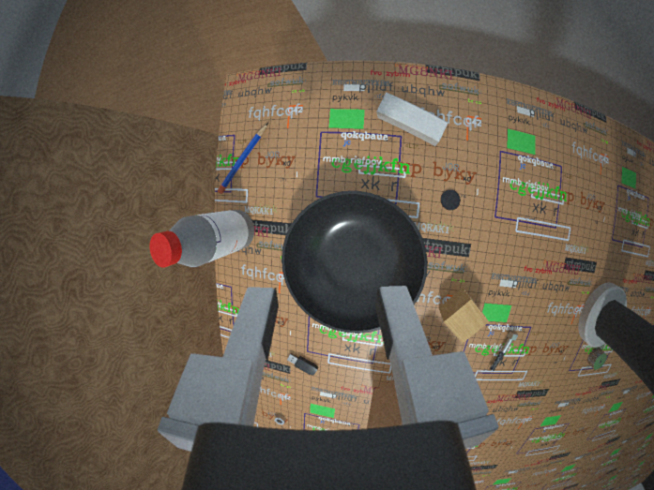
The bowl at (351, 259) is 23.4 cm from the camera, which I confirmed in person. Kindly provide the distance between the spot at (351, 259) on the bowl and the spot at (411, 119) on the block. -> 12.9 cm
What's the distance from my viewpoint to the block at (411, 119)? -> 18.2 cm
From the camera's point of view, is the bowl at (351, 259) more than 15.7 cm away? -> Yep
